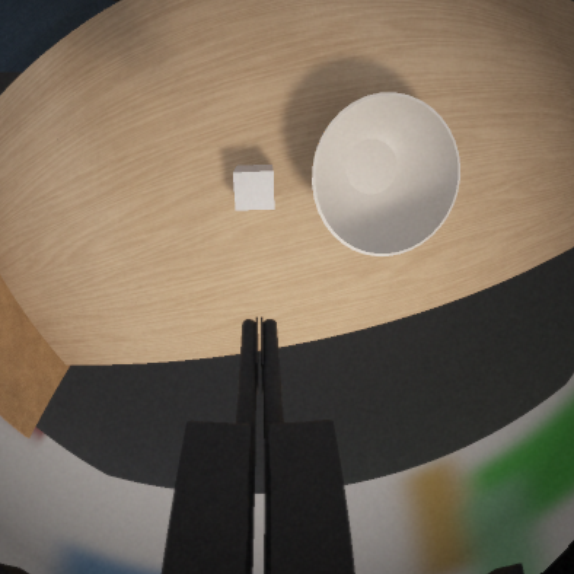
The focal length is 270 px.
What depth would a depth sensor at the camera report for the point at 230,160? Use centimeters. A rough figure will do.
26 cm
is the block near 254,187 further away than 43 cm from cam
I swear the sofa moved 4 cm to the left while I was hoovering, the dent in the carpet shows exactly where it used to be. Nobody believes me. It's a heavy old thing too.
no
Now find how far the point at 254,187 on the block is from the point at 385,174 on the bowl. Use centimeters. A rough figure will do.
15 cm
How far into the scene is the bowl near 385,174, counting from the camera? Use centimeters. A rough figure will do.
28 cm
